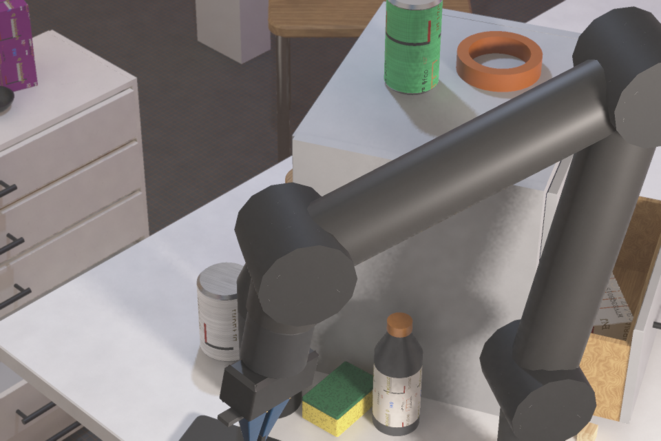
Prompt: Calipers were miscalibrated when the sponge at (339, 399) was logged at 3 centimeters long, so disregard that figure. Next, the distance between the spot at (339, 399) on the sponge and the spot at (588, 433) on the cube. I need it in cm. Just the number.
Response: 30

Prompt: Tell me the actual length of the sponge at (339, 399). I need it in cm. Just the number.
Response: 10

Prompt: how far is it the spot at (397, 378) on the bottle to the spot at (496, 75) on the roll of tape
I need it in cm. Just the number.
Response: 38

